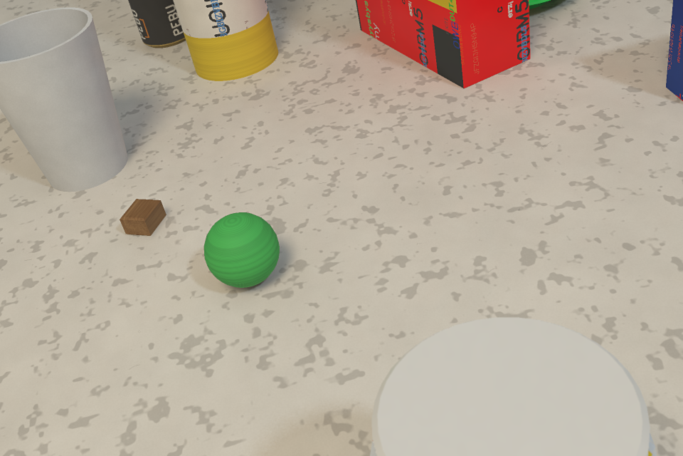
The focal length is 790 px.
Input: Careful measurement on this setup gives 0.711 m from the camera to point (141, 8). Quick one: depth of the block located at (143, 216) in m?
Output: 0.49
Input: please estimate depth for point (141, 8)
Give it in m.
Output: 0.711
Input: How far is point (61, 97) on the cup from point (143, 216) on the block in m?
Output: 0.098
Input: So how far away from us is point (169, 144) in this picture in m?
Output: 0.588
